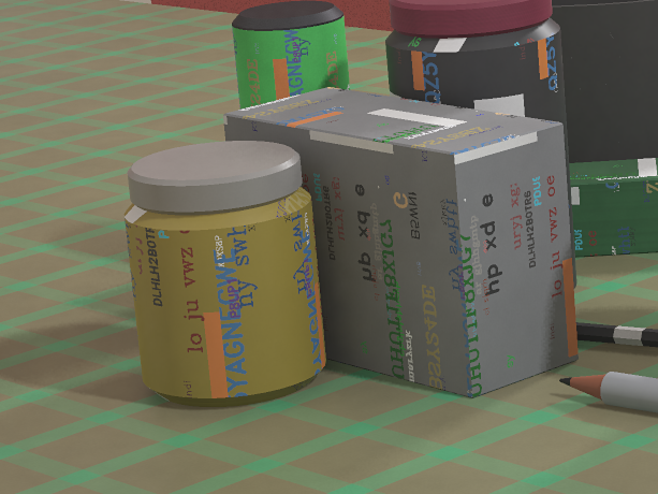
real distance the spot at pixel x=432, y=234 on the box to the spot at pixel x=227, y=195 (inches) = 3
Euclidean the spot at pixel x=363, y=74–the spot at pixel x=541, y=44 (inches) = 24
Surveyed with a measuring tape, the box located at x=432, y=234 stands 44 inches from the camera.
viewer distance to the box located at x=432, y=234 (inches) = 44
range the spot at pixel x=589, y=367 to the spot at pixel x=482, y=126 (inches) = 4
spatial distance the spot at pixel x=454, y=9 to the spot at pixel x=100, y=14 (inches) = 39
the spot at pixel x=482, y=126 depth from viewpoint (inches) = 45
